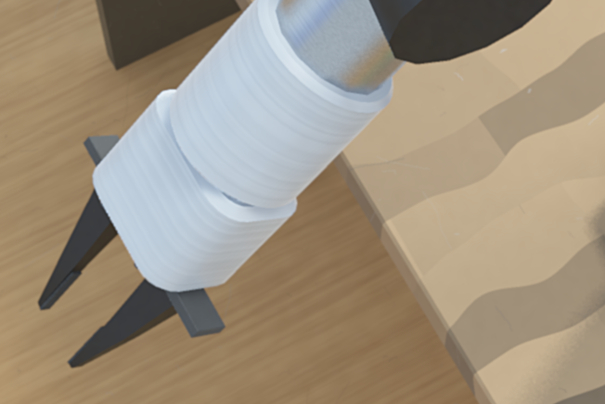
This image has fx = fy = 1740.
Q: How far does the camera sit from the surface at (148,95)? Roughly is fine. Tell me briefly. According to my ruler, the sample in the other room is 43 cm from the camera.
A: Approximately 171 cm.
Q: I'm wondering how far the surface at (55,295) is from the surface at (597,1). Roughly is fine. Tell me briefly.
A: I get 41 cm.
